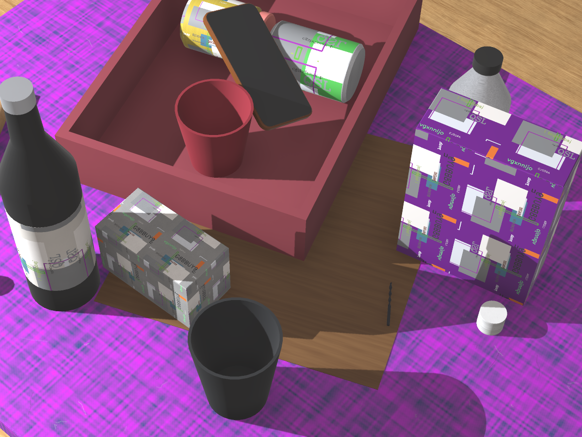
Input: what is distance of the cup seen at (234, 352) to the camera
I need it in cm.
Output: 113.7 centimeters
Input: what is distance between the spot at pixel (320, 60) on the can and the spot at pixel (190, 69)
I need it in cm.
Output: 18 centimeters
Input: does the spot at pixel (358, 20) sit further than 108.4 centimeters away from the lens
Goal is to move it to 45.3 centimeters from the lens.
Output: Yes
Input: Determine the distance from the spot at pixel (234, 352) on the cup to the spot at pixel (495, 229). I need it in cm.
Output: 29.3 centimeters
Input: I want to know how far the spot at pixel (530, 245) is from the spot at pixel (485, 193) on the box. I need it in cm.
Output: 7.5 centimeters
